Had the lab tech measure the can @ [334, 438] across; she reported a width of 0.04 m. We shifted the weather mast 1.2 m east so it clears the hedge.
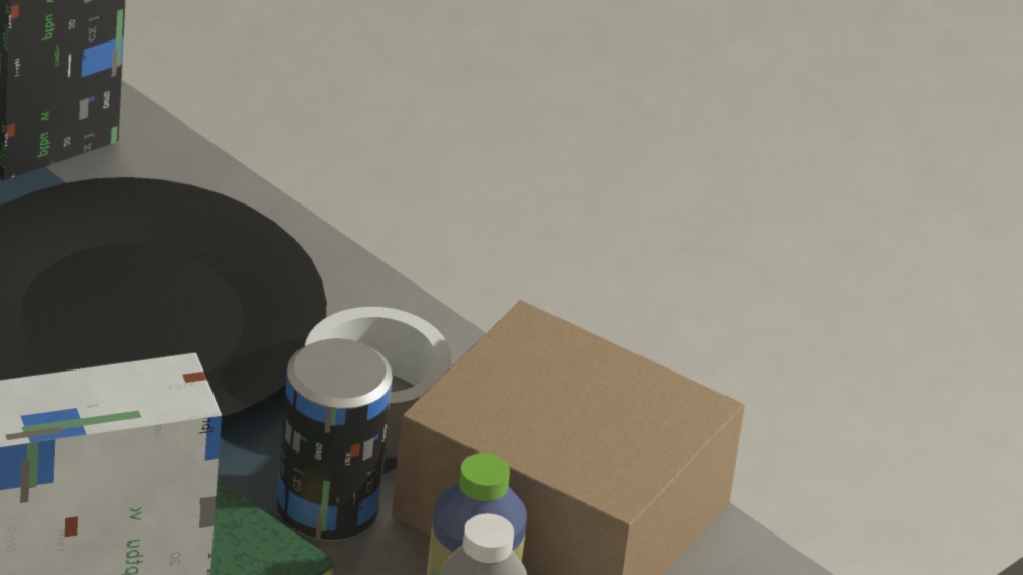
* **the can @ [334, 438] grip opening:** 0.04 m
